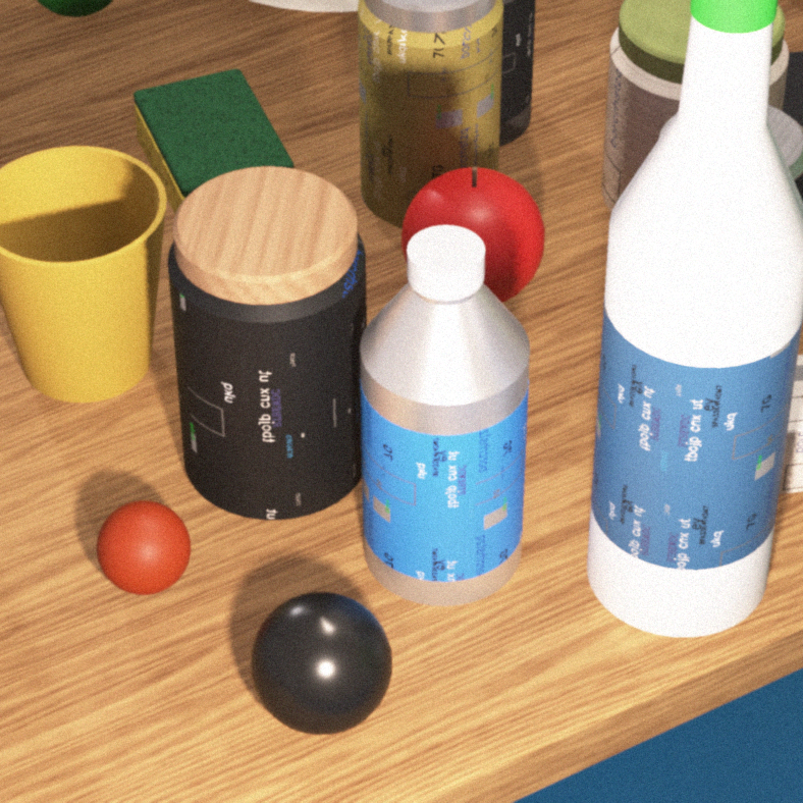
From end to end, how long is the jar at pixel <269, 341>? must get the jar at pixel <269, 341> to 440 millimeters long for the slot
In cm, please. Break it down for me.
Depth ≈ 109.8 cm
Edge pixels: (264, 167), (273, 519)
Apparent span = √((273 − 264)² + (519 − 167)²) = 352 px
Focal length ≈ 2590 px
Actual span = depth × apparent span / focal length = 109.8 × 352 / 2590 = 14.9 cm
